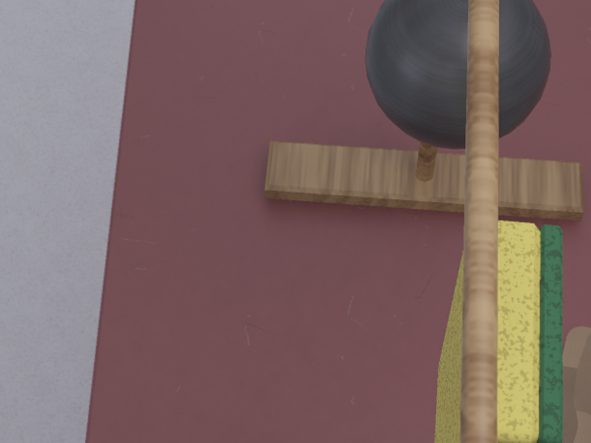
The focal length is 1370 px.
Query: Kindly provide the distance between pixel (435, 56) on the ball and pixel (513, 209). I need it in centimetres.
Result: 23.8
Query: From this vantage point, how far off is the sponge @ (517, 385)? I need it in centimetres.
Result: 35.9
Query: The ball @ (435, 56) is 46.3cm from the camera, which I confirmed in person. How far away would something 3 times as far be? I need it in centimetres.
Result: 138.9
